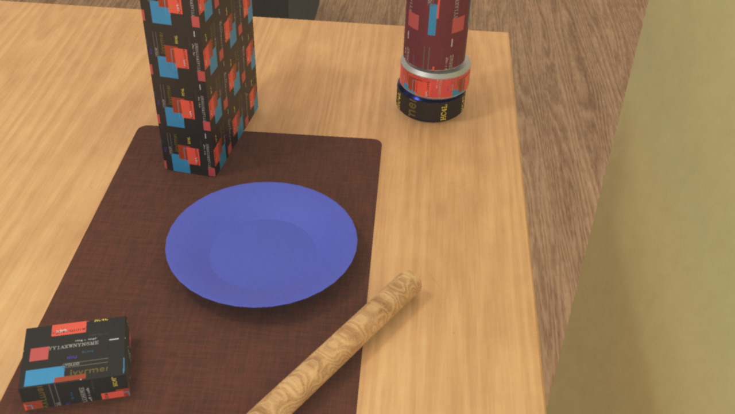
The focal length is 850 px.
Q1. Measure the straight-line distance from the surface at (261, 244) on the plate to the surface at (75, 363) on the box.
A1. Roughly 223mm in a straight line.

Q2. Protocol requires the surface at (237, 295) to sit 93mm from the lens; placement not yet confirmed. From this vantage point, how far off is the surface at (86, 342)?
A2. The surface at (86, 342) sits about 711mm away.

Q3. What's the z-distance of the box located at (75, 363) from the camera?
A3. Close to 694mm.

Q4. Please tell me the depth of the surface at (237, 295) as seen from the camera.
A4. 781mm.

